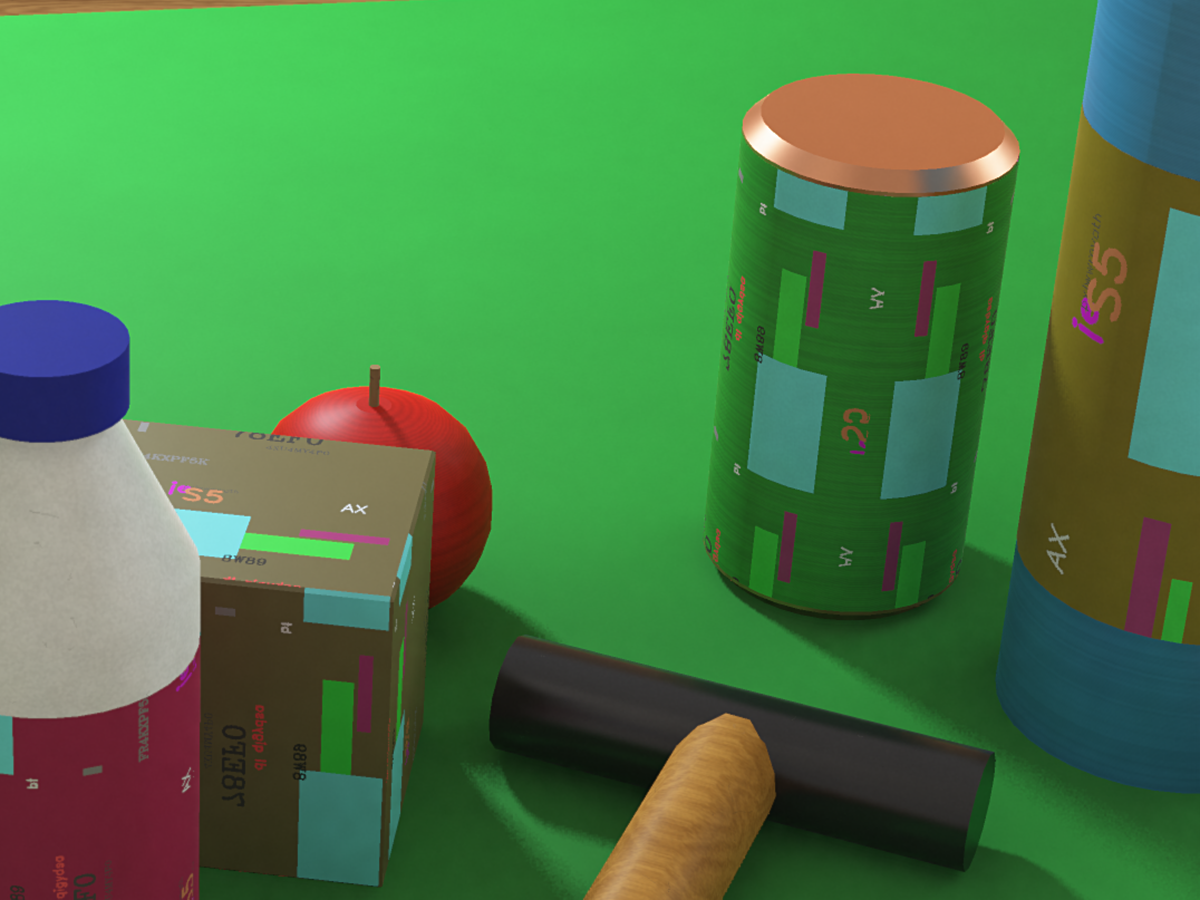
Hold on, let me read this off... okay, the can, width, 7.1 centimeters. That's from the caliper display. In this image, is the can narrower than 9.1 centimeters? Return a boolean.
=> true
